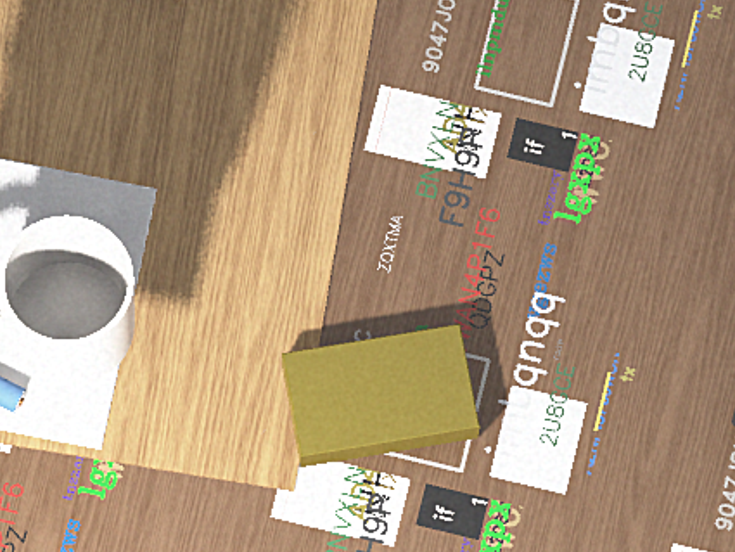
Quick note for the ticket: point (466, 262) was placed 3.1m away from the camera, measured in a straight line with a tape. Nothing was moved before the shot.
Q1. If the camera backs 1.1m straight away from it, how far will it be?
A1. 4.2m.

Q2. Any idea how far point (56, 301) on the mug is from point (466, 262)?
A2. 0.24m.

